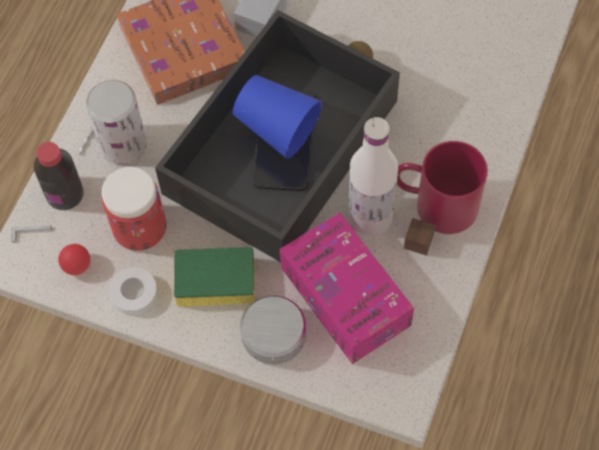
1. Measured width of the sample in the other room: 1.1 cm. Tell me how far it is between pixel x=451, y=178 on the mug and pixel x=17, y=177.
approx. 139 cm
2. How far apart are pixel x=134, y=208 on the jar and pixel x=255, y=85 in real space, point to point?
approx. 24 cm
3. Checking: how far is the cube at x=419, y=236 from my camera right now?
approx. 165 cm
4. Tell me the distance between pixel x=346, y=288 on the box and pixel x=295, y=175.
approx. 21 cm
